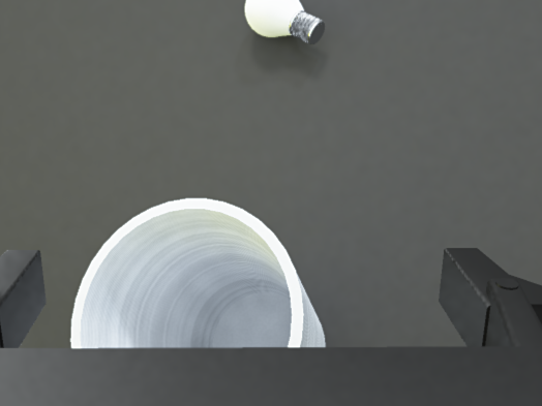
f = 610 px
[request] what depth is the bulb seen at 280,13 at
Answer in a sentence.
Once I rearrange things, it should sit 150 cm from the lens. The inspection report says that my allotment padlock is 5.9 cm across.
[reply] The bulb seen at 280,13 has a depth from the camera of 26.9 cm.
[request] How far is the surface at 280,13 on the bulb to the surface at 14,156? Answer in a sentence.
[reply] As the crow flies, the surface at 280,13 on the bulb to the surface at 14,156 is 15.7 cm.
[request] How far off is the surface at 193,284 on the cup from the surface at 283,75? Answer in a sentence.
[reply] The direct distance between the surface at 193,284 on the cup and the surface at 283,75 works out to 11.3 cm.
